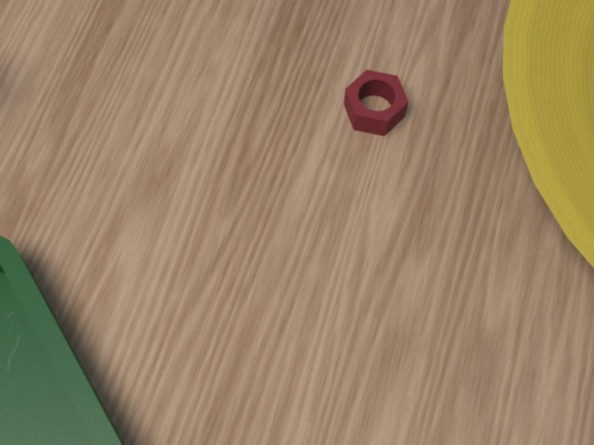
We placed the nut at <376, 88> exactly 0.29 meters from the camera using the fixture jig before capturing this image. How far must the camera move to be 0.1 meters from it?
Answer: 0.19 meters
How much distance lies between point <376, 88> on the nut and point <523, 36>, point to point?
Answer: 0.049 meters
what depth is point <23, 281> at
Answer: 0.245 meters
